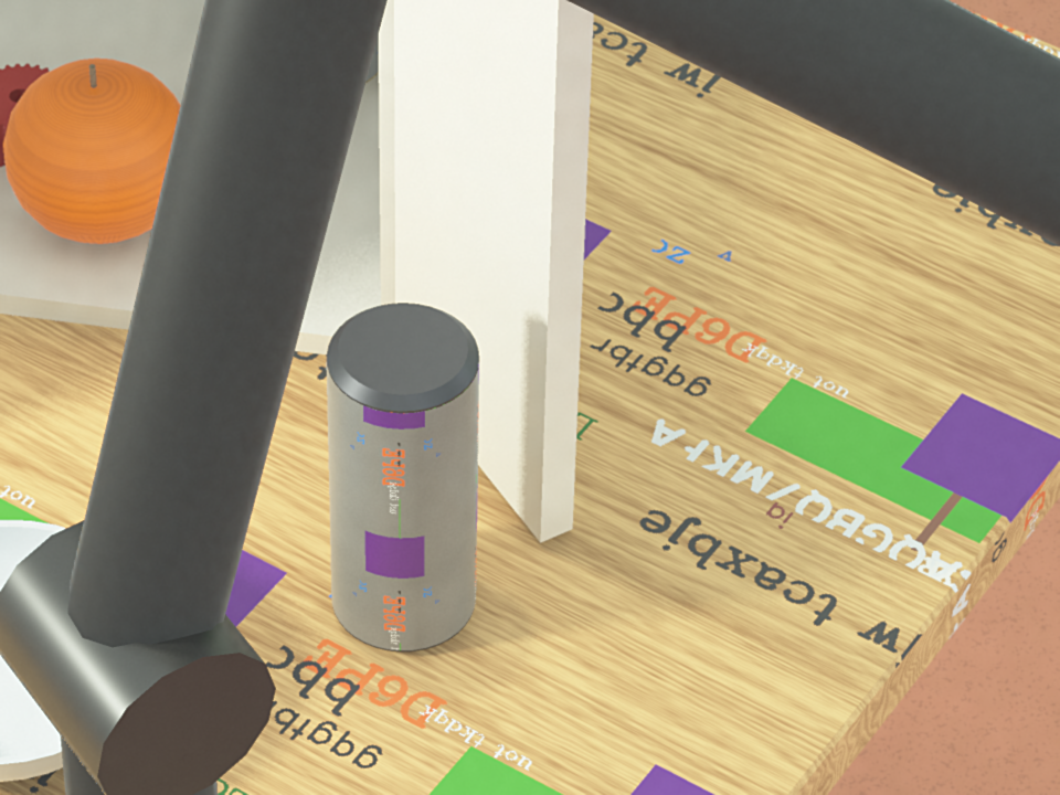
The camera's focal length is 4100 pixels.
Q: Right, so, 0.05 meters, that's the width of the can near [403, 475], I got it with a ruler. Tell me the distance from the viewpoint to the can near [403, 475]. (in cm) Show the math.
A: Physical size ~ 5.0 cm (as stated)
Opposite edges: (330, 479), (477, 475)
Size in the image = sqrt((477 - 330)**2 + (479 - 475)**2) = 147 px
Depth = focal length * physical size / size in the image = 4100 * 5.0 / 147 = 139.5 cm
